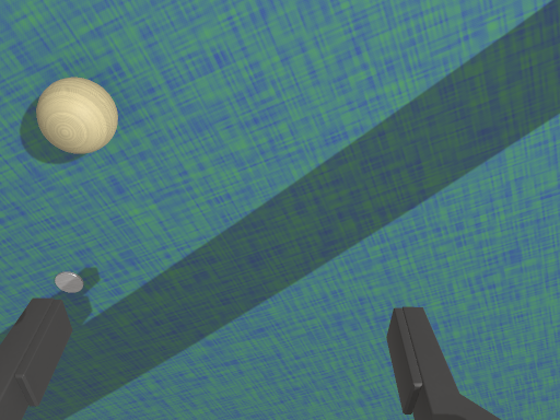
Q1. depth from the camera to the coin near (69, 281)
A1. Its depth is about 34.5cm.

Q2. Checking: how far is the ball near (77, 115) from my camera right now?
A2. Maybe 23.3cm.

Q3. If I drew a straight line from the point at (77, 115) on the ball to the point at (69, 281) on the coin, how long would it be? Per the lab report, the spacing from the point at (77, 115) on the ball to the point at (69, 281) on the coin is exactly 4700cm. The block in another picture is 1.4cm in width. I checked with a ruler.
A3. It looks closer to 15.9cm, so I'd double-check that 4700cm.

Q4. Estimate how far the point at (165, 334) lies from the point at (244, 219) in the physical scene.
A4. I get 13.4cm.

